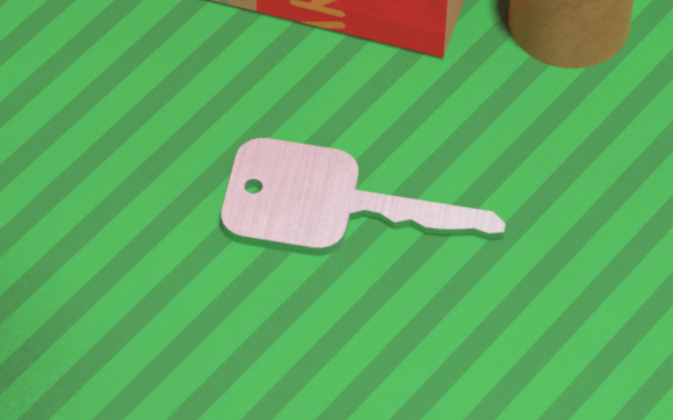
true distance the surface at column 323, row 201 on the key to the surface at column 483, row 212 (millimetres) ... 34
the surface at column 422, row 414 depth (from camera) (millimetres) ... 628
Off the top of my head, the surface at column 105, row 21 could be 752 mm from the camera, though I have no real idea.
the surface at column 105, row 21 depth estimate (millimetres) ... 689
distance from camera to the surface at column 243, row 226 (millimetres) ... 652
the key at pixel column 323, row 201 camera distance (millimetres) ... 656
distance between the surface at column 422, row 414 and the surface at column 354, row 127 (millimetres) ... 75
